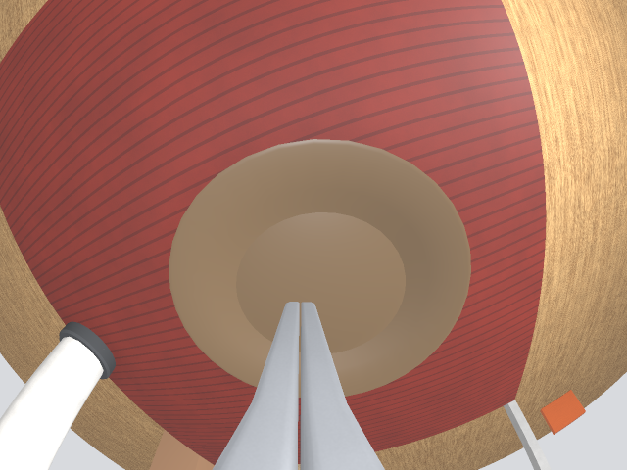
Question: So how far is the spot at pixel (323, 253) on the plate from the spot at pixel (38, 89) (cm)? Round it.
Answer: 32 cm

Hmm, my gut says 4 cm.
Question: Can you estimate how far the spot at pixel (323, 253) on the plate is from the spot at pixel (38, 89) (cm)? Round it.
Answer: 32 cm

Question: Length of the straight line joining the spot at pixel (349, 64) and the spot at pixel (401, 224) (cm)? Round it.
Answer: 12 cm

